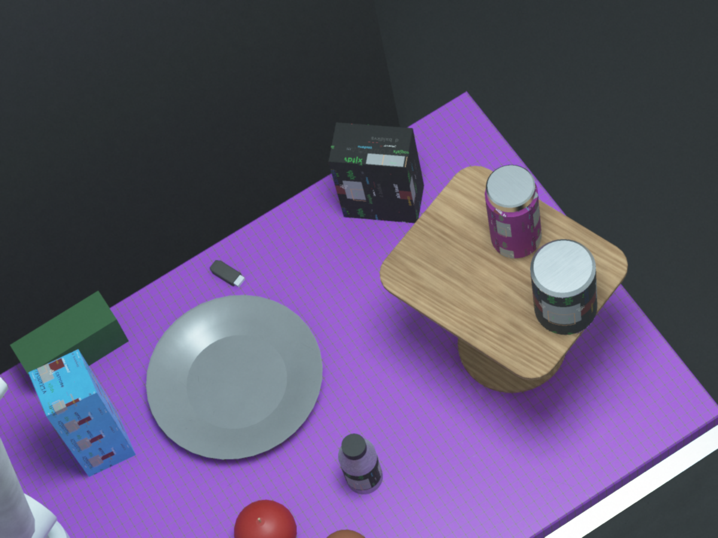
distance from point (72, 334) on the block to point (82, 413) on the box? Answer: Going straight from point (72, 334) on the block to point (82, 413) on the box covers 0.2m.
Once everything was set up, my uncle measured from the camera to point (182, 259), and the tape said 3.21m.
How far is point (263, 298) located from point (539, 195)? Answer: Measured point to point, point (263, 298) and point (539, 195) are 0.4m apart.
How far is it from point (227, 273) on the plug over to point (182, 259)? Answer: The straight-line distance between point (227, 273) on the plug and point (182, 259) is 0.62m.
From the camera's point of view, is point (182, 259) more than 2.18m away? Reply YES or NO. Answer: YES.
